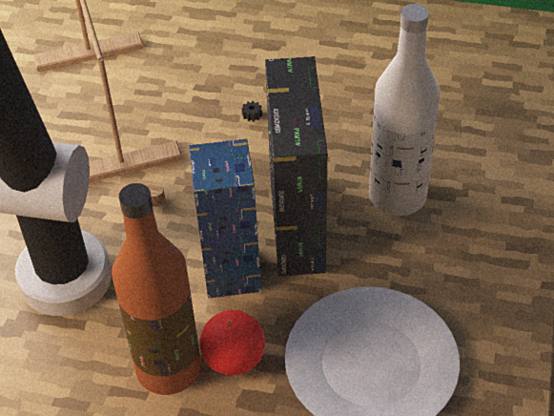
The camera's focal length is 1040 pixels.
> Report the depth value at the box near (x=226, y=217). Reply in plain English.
45.4 inches.
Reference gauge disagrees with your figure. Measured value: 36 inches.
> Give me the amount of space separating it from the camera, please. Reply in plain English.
No need to estimate: it's 36 inches.
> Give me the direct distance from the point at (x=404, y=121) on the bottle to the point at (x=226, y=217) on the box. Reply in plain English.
Straight line: 7.5 inches.
